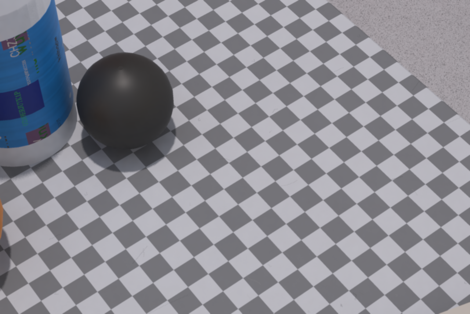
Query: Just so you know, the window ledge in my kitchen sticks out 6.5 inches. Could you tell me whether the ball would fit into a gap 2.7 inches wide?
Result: Yes.
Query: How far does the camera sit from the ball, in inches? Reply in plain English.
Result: Roughly 19.3 inches from the viewpoint.
